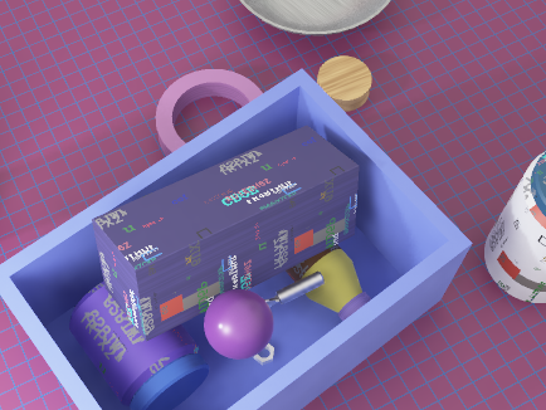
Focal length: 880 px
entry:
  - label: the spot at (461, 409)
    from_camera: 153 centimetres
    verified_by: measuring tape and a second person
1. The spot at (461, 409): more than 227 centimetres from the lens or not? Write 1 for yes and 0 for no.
0
